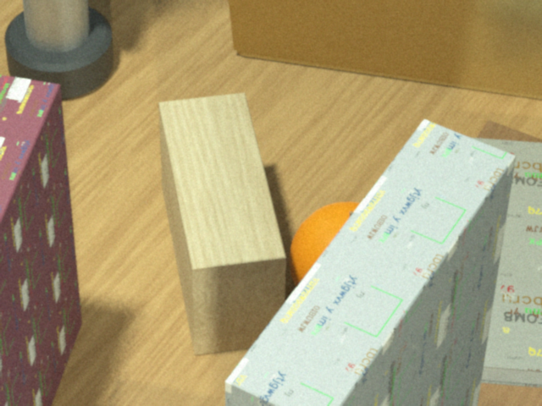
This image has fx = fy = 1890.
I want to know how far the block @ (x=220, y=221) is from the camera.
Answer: 1.21 metres
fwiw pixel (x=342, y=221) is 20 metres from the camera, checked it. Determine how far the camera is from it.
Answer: Roughly 1.23 metres. The 20 metres figure must have the wrong number or unit.
